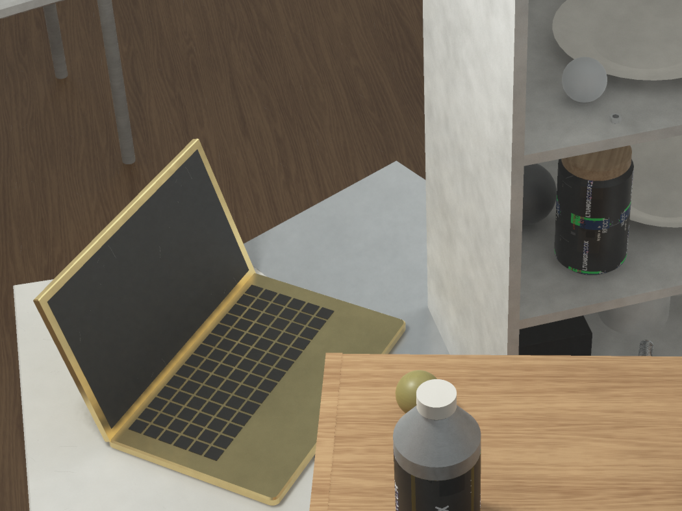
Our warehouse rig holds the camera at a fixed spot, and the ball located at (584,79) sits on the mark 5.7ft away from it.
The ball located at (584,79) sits 5.7ft from the camera.
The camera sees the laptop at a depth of 7ft.
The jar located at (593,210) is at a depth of 6ft.
